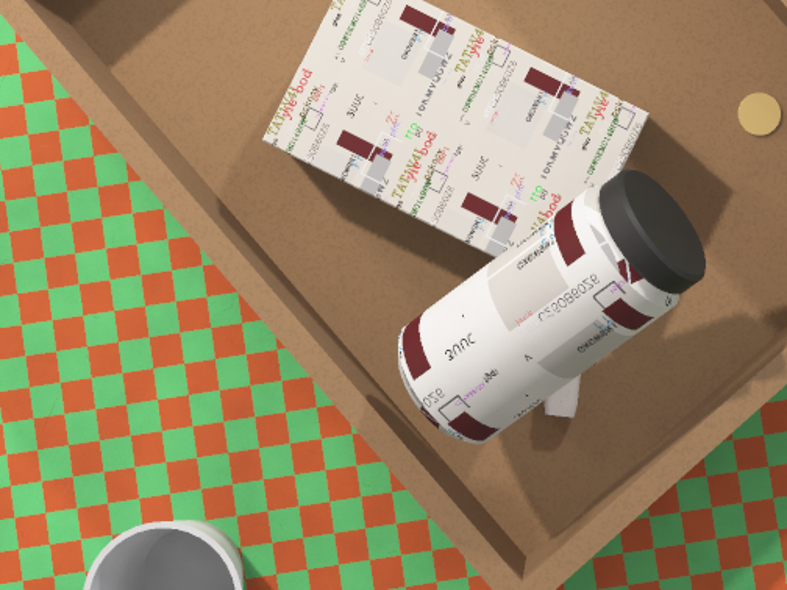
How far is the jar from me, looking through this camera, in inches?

44.5 in

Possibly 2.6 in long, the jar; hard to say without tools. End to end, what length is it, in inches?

6 in

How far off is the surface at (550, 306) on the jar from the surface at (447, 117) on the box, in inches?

4.8 in

